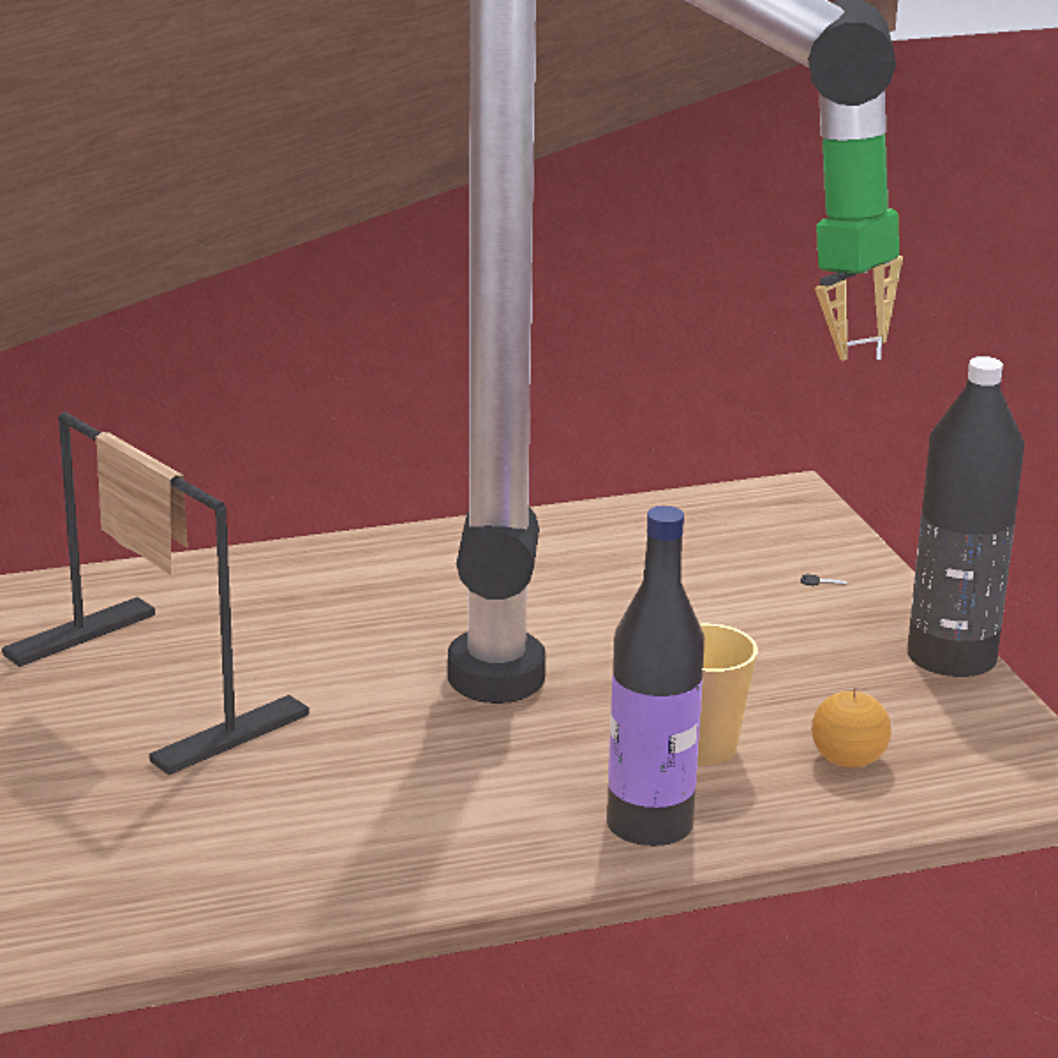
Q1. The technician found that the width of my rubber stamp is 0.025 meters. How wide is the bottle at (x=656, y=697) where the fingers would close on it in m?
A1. 0.07 meters.

